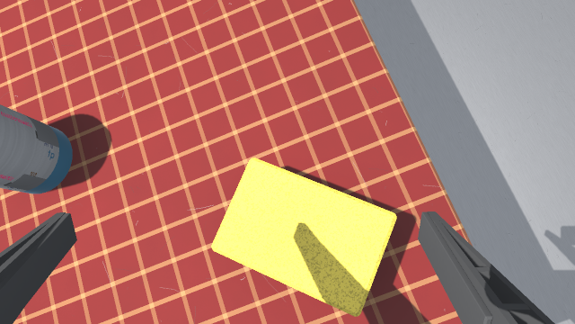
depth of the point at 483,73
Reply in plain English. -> About 122.6 cm from the camera.
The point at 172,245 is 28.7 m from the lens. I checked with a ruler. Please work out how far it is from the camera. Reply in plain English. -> I think there's been a mix-up: it looks like 28.7 cm, not 28.7 m.
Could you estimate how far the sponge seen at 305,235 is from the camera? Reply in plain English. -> Somewhere near 23.4 cm.
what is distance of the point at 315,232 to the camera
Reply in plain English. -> 23.3 cm.
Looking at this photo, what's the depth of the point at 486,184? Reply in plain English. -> Around 115.5 cm.
